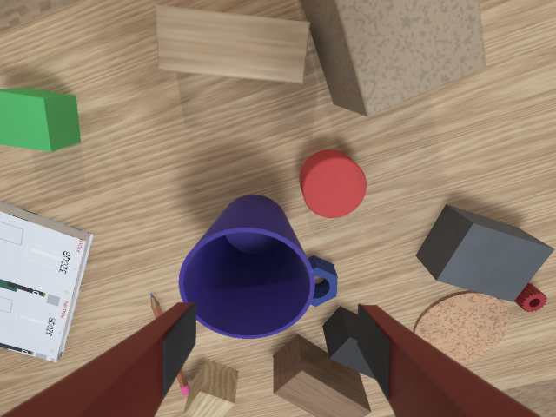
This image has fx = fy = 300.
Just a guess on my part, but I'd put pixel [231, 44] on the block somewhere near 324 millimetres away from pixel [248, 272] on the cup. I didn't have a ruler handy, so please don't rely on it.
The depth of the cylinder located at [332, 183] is 223 millimetres.
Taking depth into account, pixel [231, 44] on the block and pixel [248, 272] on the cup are 171 millimetres apart.
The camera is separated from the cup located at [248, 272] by 254 millimetres.
